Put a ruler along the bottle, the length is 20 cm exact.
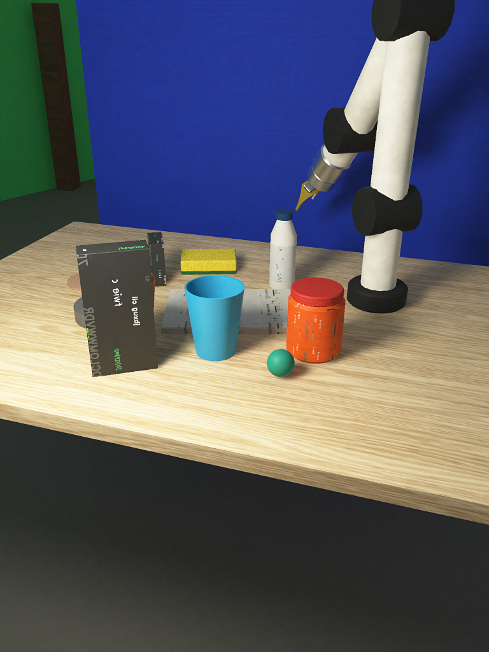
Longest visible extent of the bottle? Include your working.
Real span = 20.0 cm (given)
No estimate is needed, so the answer is 20.0 cm.
